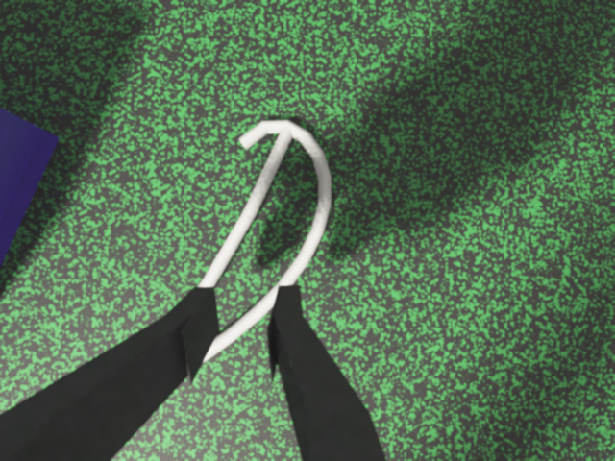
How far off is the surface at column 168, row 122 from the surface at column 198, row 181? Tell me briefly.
Somewhere around 3.5 centimeters.
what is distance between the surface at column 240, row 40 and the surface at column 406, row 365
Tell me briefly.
Looks like 19.1 centimeters.
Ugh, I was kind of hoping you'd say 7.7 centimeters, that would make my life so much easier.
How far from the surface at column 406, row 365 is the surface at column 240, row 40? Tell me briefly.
~19.1 centimeters
